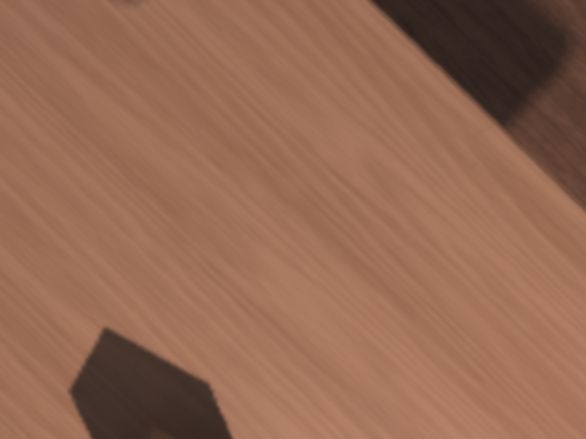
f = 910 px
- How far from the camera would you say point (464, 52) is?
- 107.7 cm.
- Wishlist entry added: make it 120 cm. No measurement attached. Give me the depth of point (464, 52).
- 107.7 cm.
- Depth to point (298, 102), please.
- 30.6 cm.
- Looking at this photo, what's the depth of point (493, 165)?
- 31.7 cm.
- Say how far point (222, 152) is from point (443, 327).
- 9.5 cm.
